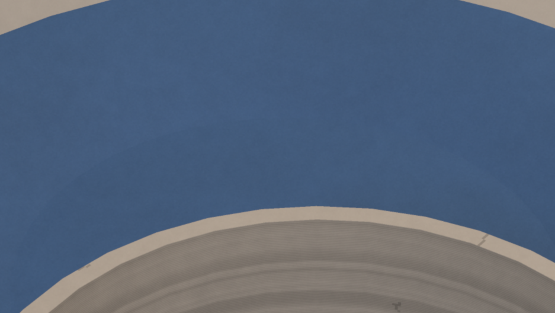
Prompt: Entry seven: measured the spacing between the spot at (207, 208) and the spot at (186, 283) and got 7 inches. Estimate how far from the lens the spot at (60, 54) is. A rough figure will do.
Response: 16 inches

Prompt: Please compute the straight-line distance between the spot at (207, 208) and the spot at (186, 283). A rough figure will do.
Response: 7 inches

